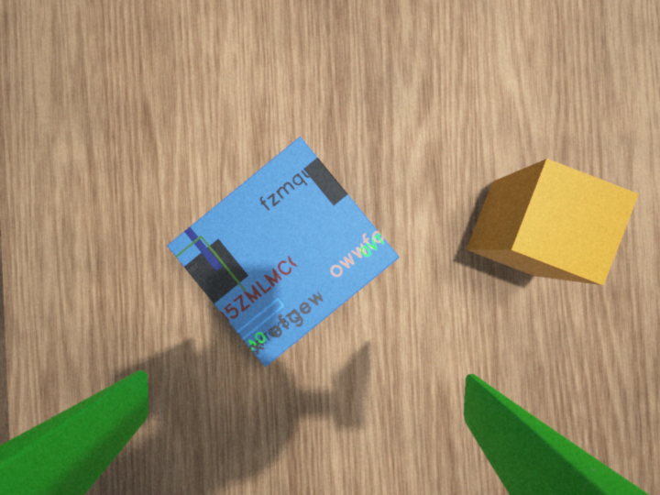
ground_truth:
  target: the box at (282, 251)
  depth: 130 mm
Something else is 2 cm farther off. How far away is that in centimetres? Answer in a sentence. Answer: It works out to 15 cm.
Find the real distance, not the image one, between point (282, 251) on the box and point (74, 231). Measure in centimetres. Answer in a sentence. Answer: A string stretched from point (282, 251) on the box to point (74, 231) would measure 11.2 cm.
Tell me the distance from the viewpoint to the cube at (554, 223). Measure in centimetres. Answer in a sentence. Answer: Relative to the camera, the cube at (554, 223) sits at a depth of 11.1 cm.
